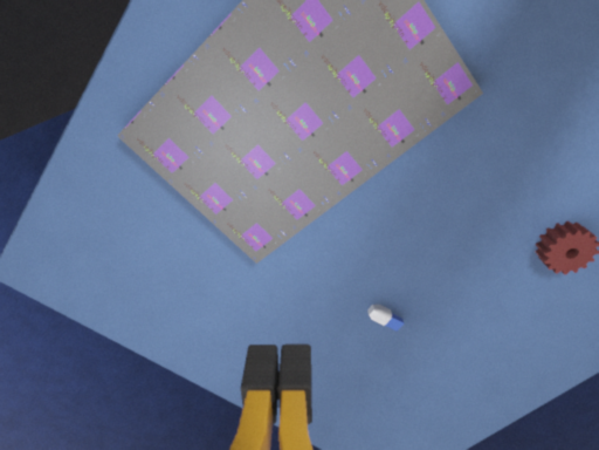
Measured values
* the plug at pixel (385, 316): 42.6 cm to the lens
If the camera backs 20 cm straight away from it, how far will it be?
62.6 cm
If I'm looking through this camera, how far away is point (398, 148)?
About 33.5 cm
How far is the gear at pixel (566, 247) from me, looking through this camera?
About 37.4 cm
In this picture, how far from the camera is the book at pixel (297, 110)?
About 32.2 cm
